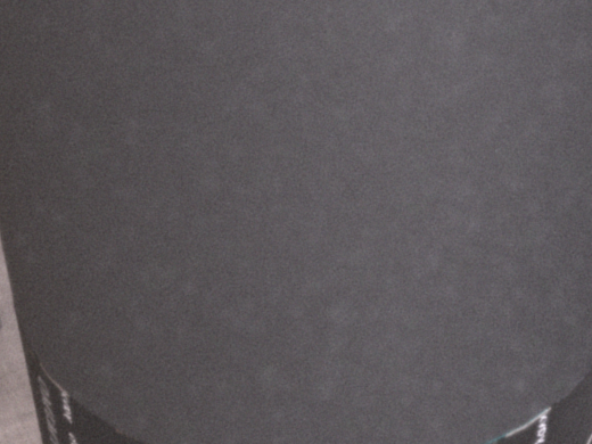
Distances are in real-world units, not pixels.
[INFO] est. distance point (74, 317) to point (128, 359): 0.9 centimeters.
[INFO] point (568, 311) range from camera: 18.8 centimeters.
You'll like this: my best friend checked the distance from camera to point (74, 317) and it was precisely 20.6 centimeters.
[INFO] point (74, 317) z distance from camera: 20.6 centimeters.
